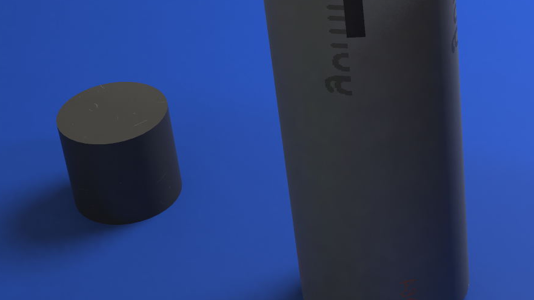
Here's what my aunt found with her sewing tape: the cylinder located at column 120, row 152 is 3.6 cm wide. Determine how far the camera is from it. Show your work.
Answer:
Actual span ≈ 3.6 cm (given)
Endpoints: (66, 164), (174, 142)
Span in pixels = √((174 − 66)² + (164 − 142)²) = 110 px
Focal length ≈ 1500 px
Depth = focal length × actual span / span in pixels = 1500 × 3.6 / 110 = 49.1 cm
